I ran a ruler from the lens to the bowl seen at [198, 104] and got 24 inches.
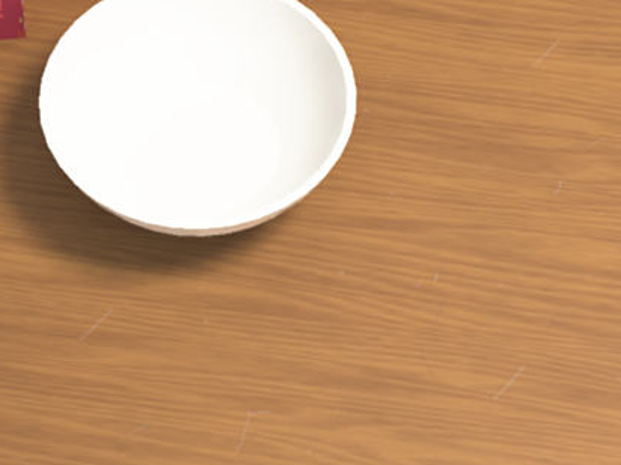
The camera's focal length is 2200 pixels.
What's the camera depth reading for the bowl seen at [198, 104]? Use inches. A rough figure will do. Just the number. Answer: 24
